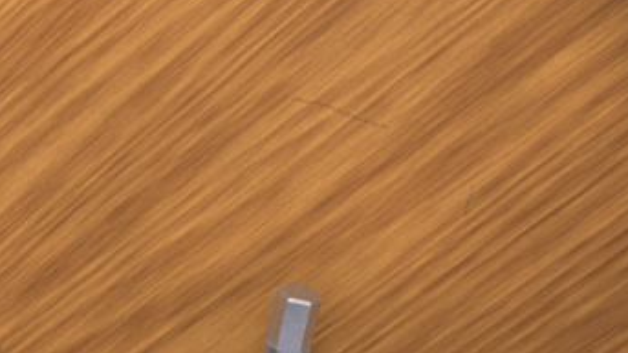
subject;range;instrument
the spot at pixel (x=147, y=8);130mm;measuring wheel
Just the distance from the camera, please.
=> 130mm
